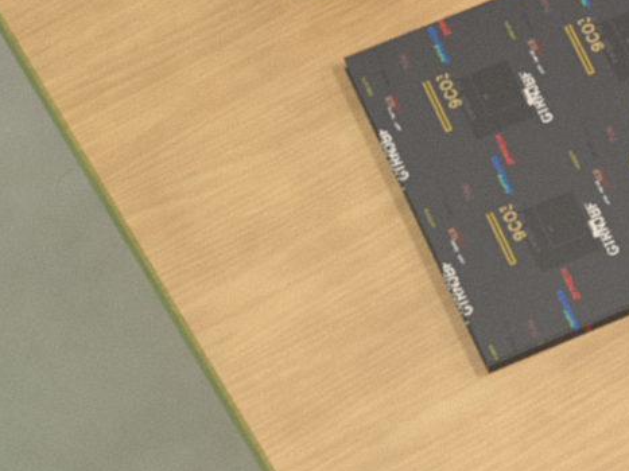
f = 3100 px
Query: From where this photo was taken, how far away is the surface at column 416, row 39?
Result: 1.39 metres
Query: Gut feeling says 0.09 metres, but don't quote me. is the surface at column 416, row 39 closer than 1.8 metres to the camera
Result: Yes
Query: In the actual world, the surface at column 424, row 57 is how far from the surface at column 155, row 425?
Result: 0.67 metres
